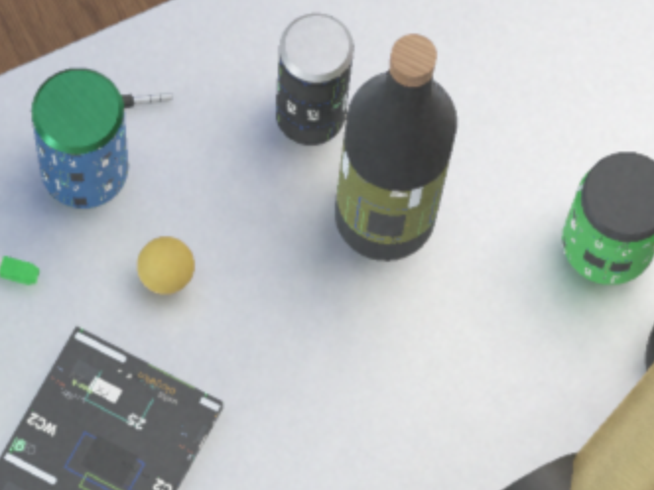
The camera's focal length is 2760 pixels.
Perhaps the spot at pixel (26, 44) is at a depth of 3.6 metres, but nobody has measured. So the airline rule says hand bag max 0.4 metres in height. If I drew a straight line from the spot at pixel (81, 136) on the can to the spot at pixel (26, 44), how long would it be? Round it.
1 metre
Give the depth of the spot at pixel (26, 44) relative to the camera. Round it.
2.9 metres
